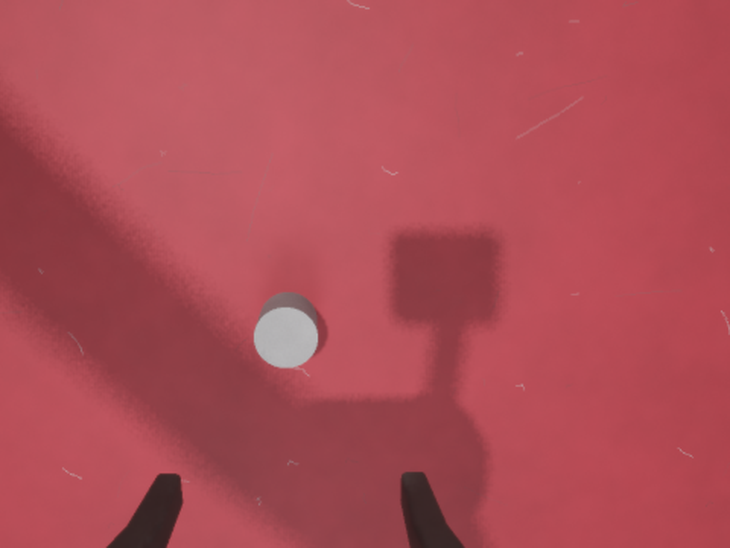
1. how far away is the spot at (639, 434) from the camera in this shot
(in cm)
29.9 centimetres
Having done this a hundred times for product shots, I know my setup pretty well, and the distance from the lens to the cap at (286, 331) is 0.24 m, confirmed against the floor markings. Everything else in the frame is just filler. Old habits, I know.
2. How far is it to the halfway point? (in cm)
12 centimetres
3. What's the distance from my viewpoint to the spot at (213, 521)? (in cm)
28.8 centimetres
